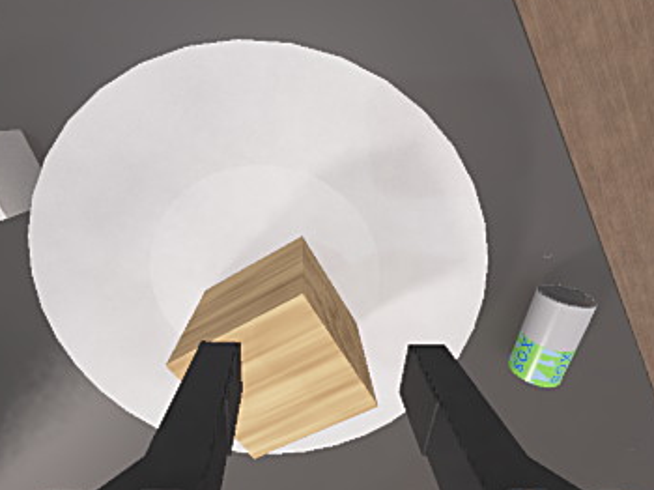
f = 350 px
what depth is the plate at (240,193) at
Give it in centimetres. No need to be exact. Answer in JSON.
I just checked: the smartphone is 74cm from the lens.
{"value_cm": 17}
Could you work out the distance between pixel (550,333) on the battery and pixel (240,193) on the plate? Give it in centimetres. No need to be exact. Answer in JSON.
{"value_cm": 17}
